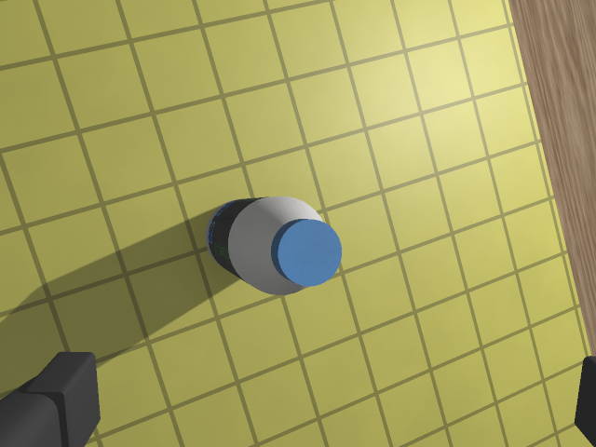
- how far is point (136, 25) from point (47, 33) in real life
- About 0.056 metres.
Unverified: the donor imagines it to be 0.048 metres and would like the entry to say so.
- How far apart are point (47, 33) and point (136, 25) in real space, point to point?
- About 0.056 metres.
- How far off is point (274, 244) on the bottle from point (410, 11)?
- About 0.268 metres.
